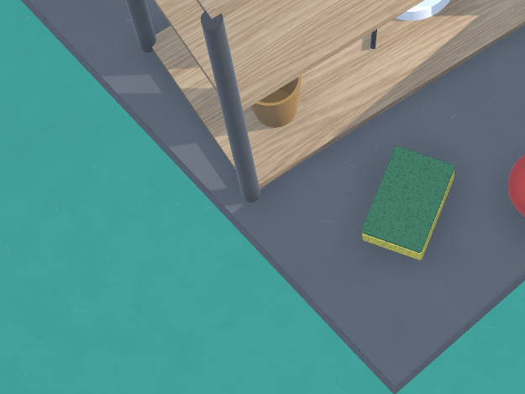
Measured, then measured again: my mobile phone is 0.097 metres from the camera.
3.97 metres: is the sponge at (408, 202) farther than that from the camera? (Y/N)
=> N
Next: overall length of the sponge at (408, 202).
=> 0.11 metres
